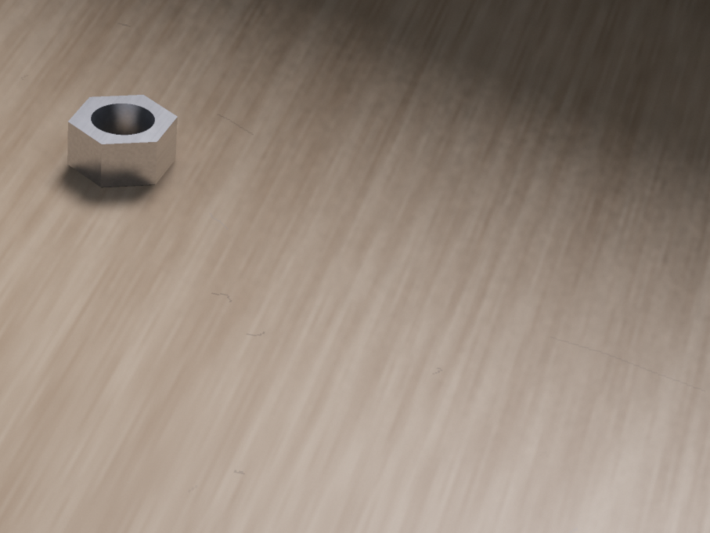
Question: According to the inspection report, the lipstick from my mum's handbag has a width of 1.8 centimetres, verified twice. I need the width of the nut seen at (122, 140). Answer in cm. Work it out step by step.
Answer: Depth: about 54.1 cm
Edges: (68, 141), (175, 141)
Size in the image = 175 - 68 = 107 px
Focal length: about 2690 px
Actual size = depth * size in the image / focal length = 54.1 * 107 / 2690 = 2.2 cm
